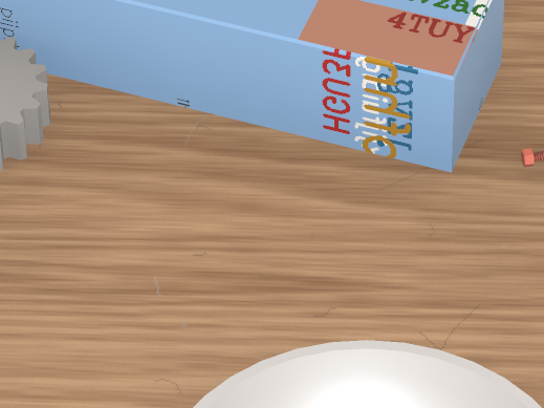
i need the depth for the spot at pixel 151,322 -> Approximately 921 mm.
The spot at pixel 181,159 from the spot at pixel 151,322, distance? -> About 64 mm, straight-line.
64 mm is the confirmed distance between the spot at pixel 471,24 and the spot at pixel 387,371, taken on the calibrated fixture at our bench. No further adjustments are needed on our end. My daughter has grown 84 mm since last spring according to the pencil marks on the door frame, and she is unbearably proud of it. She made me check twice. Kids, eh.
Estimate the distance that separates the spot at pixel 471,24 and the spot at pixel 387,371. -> 64 mm
